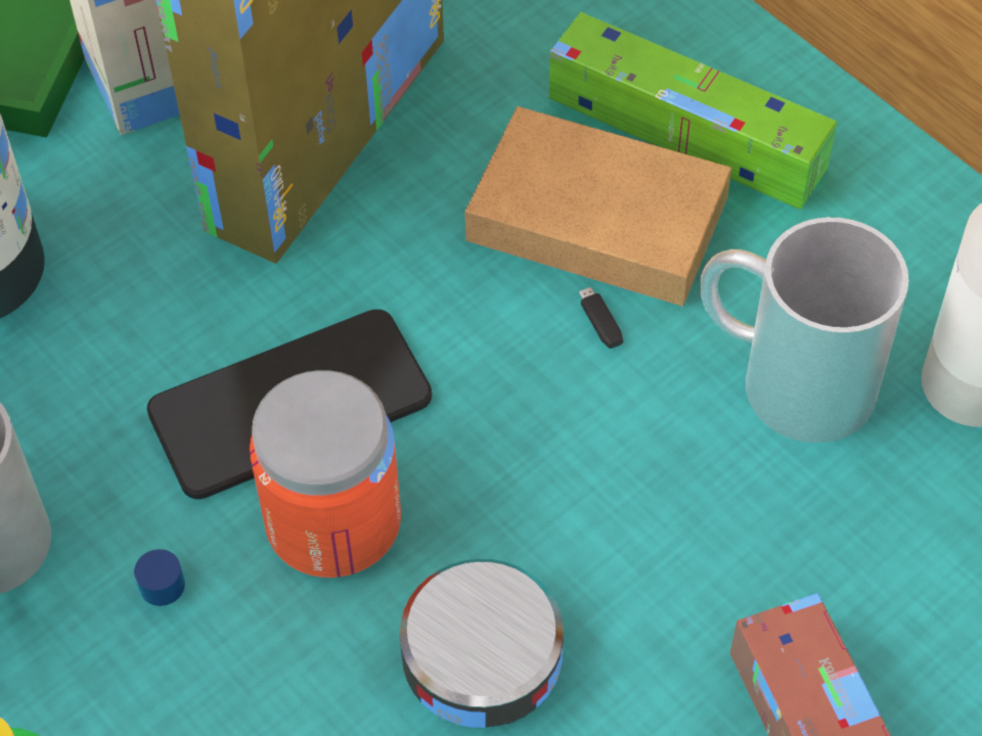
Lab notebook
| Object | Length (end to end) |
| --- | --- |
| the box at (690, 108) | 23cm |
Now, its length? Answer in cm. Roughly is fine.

23

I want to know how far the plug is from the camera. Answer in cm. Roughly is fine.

148

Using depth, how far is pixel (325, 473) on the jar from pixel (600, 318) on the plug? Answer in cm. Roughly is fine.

30

